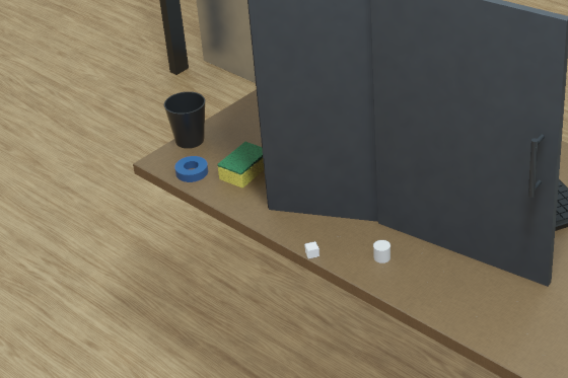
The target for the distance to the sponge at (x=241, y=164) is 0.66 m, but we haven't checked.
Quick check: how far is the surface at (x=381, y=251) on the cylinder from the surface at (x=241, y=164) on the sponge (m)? 0.4 m
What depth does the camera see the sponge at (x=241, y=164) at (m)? 2.47 m
